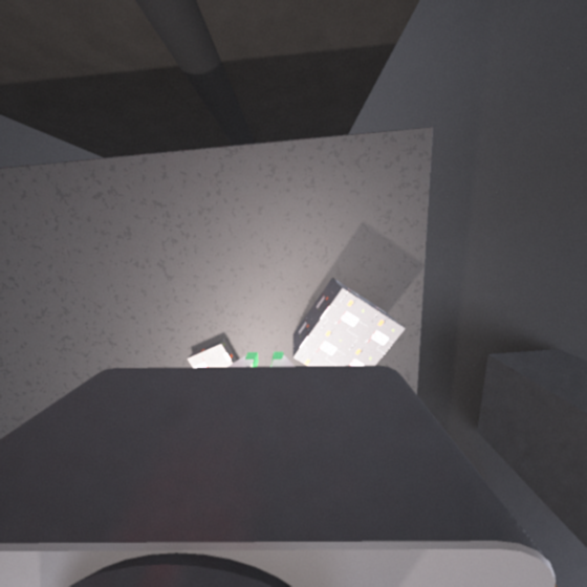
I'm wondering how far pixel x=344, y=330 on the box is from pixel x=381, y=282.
129 millimeters.

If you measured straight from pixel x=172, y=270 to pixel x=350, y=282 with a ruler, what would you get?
312 millimeters.

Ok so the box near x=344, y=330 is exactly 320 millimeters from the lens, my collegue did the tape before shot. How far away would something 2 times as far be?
640 millimeters.

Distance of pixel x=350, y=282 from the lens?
389 millimeters.

